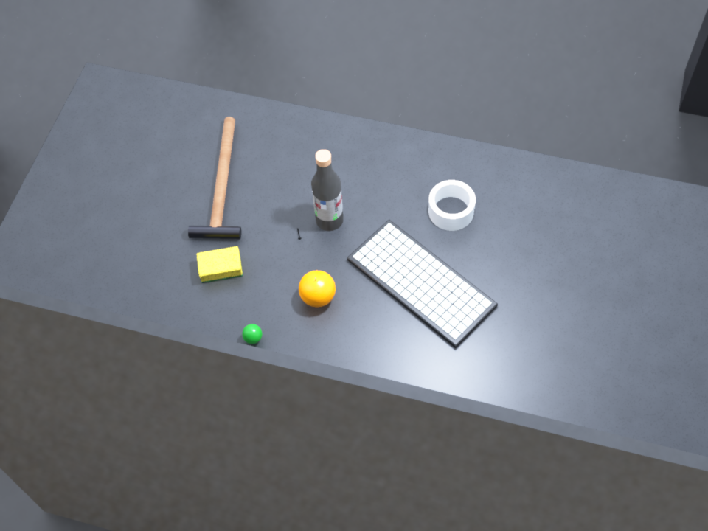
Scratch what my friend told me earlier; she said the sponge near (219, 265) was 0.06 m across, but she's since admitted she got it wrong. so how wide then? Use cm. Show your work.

Depth: about 212.4 cm
Opposite edges: (217, 250), (222, 279)
Span in the image = sqrt((222 - 217)^2 + (279 - 250)^2) = 29 px
Focal length: about 1020 px
True span = depth * span in the image / focal length = 212.4 * 29 / 1020 = 6.0 cm
